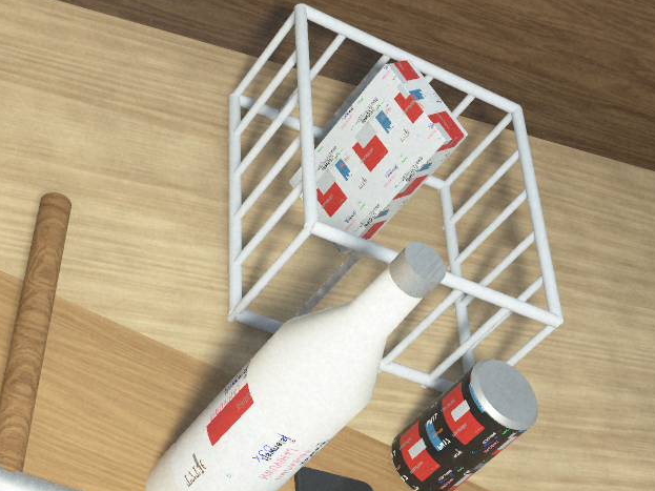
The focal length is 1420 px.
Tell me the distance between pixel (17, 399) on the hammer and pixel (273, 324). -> 268 mm
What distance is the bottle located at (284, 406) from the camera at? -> 905 mm
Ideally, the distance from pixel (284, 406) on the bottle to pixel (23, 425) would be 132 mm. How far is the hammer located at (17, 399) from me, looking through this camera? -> 978 mm
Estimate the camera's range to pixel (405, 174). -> 1240 mm
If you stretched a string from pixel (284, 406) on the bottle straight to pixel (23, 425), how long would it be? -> 191 mm
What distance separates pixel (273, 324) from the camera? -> 1182 mm
